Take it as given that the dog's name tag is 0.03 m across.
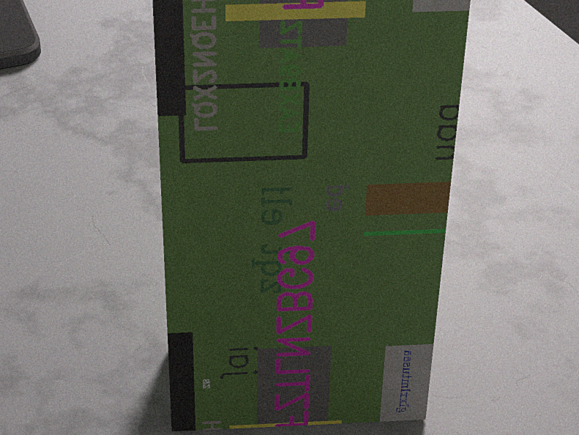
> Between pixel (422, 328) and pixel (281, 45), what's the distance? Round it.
0.11 m
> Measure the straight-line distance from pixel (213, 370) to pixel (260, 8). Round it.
0.13 m
